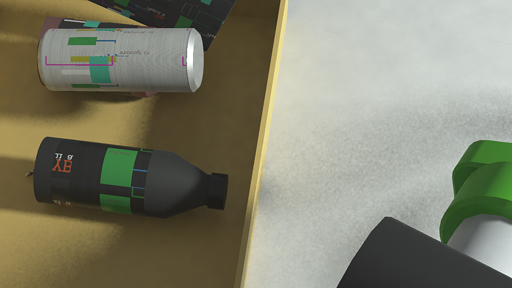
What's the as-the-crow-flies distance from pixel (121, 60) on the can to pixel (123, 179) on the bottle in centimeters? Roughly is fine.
10cm

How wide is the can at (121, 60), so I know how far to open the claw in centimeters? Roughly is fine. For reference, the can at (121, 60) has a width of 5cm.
5cm

